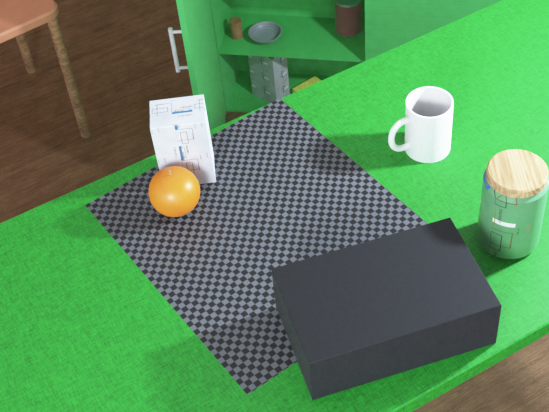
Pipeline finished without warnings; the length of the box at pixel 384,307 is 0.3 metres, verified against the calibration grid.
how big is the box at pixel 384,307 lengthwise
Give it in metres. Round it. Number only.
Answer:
0.3
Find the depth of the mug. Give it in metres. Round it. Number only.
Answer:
1.7
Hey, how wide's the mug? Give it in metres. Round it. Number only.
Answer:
0.1
